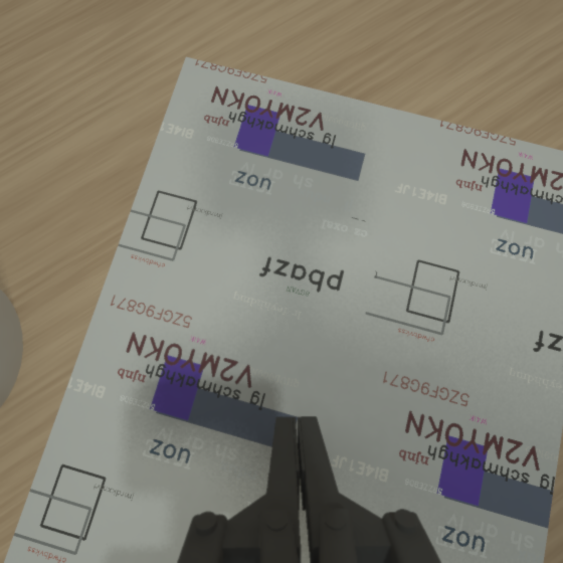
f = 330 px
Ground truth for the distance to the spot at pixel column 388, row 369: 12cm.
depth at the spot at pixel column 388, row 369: 12cm
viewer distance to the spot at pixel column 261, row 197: 13cm
